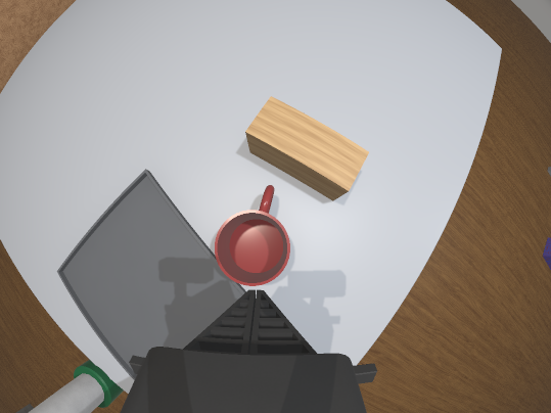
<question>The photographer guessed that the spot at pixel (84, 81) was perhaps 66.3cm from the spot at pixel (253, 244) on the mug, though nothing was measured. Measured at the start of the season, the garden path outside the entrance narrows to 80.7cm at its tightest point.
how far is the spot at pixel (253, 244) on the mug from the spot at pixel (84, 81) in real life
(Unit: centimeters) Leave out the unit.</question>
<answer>48.3</answer>
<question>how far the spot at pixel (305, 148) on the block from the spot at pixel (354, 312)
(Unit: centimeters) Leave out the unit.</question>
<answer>23.8</answer>
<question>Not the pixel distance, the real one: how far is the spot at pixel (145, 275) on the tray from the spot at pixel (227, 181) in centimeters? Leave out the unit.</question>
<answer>18.5</answer>
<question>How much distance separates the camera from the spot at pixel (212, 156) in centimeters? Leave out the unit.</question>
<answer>36.1</answer>
